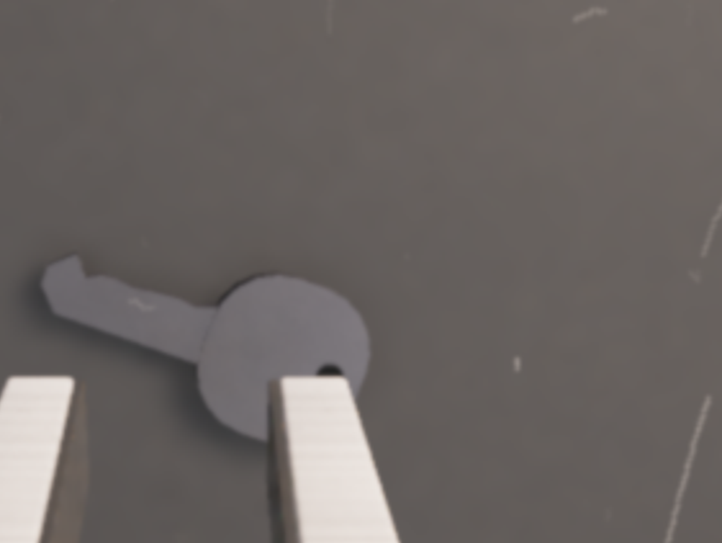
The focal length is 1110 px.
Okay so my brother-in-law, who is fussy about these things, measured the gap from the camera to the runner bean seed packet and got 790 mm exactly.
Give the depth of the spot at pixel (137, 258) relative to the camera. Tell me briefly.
About 150 mm from the camera.
